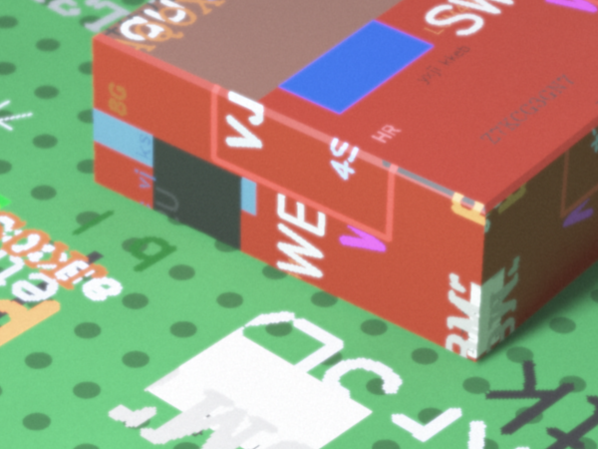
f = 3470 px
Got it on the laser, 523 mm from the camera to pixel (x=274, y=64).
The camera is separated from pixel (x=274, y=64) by 523 mm.
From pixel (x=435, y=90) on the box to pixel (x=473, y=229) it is 30 mm.
